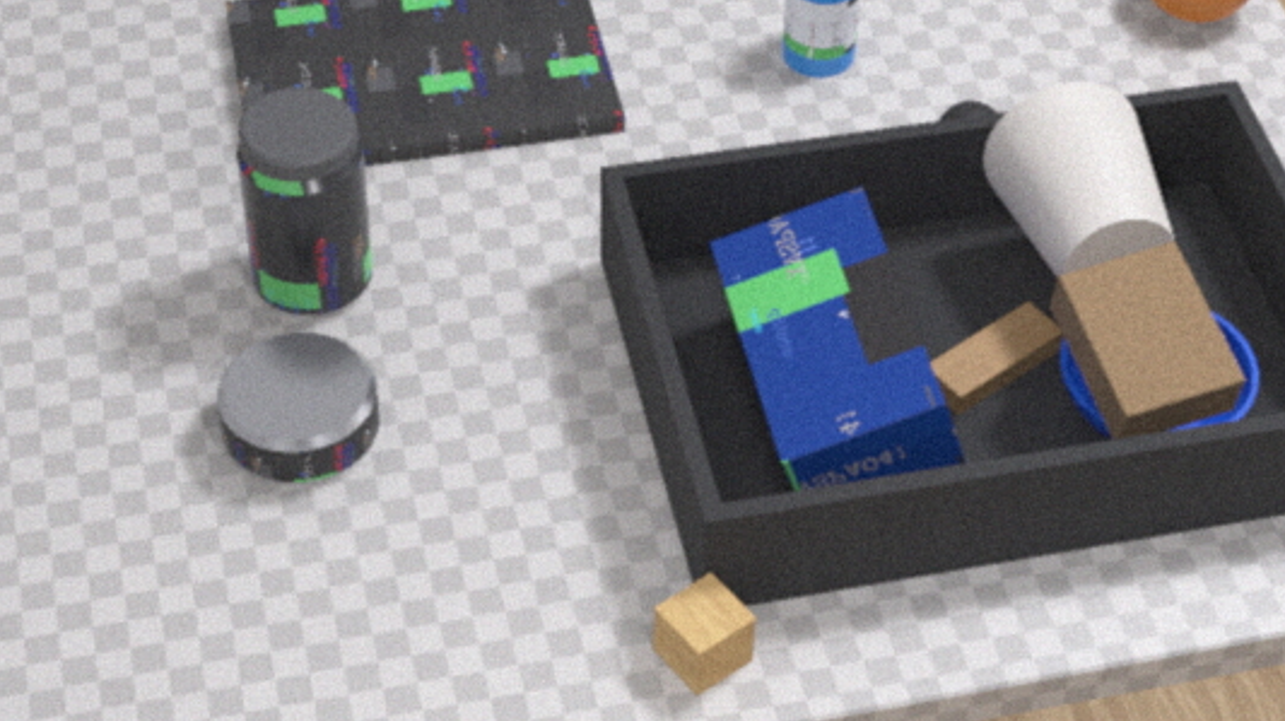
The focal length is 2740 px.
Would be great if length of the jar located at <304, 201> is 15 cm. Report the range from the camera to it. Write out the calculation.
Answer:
True span ≈ 12.9 cm
Opposite edges: (294, 87), (314, 313)
Span in pixels = √((314 - 294)² + (313 - 87)²) = 227 px
Distance from the camera = focal length · true span / span in pixels = 2740 · 12.9 / 227 = 155.7 cm
